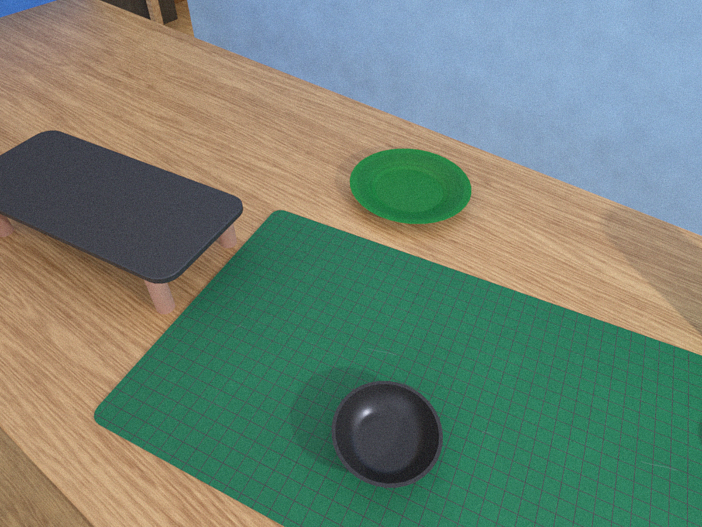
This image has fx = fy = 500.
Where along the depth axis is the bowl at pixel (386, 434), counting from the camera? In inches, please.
16.2 inches
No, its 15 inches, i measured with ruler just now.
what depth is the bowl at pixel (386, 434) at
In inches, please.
15 inches
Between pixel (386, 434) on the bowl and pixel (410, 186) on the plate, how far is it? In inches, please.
12.2 inches
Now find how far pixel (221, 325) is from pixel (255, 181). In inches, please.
8.4 inches
